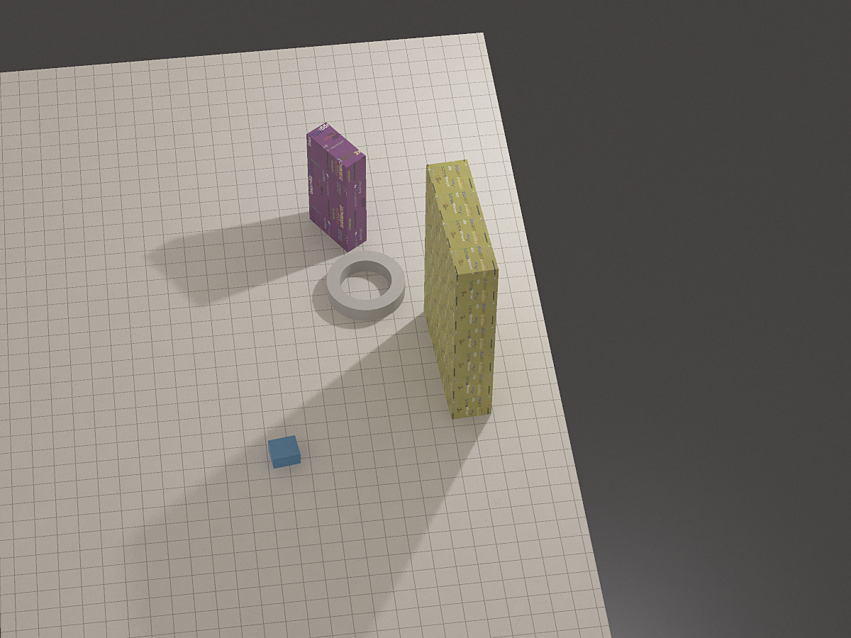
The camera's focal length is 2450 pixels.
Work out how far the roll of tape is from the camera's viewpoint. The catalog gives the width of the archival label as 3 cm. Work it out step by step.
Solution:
Physical size ~ 11.2 cm
Edge pixels: (327, 286), (404, 286)
Size in the image = 404 - 327 = 77 px
Distance = focal length * physical size / size in the image = 2450 * 11.2 / 77 = 356.4 cm
